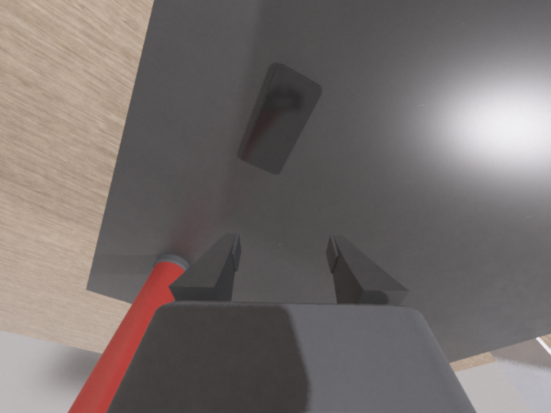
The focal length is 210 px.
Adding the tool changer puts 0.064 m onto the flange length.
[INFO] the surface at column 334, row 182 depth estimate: 0.4 m
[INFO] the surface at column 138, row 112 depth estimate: 0.335 m
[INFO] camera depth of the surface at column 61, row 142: 1.218 m
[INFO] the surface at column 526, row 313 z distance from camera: 0.656 m
